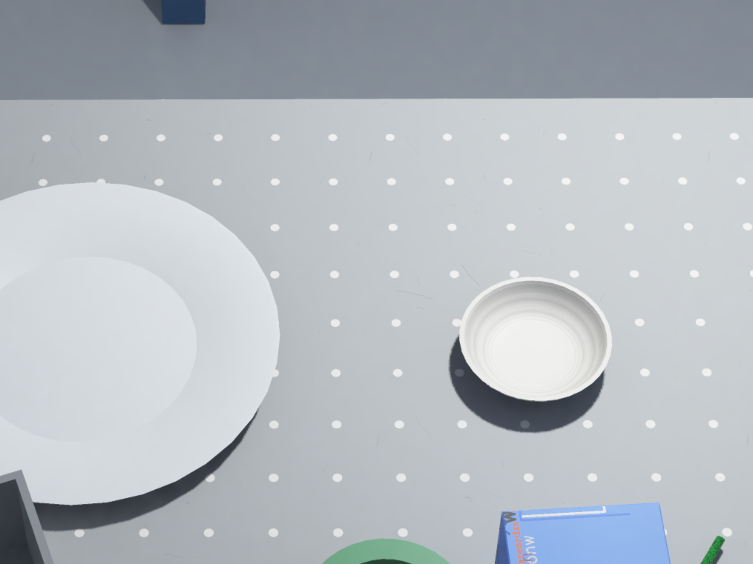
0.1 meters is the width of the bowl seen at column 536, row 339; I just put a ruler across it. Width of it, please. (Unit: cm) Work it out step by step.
Physical span = 10.0 cm (from the question)
No estimate is needed, so the answer is 10.0 cm.
